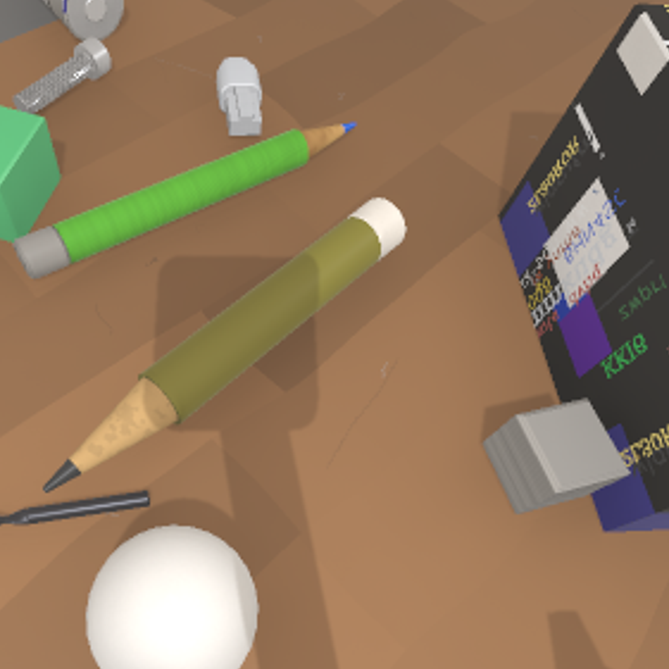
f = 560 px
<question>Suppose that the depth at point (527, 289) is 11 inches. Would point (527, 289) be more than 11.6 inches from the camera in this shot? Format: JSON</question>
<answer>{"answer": false}</answer>
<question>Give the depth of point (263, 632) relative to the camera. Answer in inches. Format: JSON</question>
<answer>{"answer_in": 6.8}</answer>
